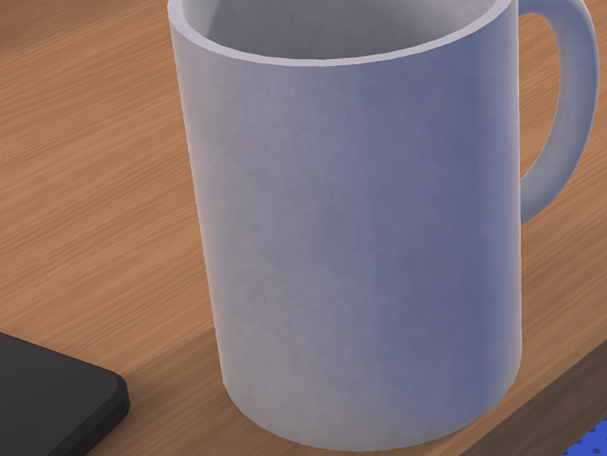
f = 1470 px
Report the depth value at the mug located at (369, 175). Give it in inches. 11.8 in
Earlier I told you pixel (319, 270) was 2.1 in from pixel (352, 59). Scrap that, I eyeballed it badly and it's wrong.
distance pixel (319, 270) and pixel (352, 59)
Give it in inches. 1.9 in
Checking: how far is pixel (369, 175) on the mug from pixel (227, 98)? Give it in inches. 1.3 in
